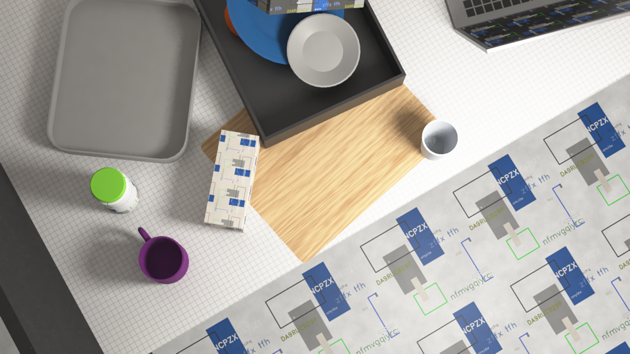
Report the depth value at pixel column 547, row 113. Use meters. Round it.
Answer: Approximately 1.9m.
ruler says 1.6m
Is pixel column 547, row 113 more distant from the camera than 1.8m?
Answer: No
